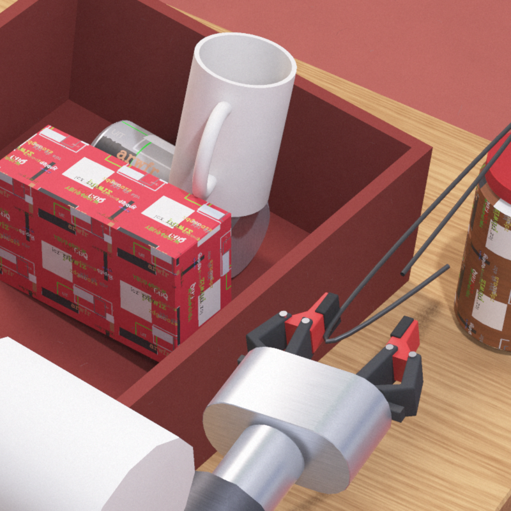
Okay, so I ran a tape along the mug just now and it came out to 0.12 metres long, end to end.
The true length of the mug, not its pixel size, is 0.12 metres.
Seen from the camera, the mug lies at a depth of 2.48 metres.
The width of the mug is 0.07 metres.
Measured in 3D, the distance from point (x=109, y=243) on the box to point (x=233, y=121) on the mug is 0.12 metres.
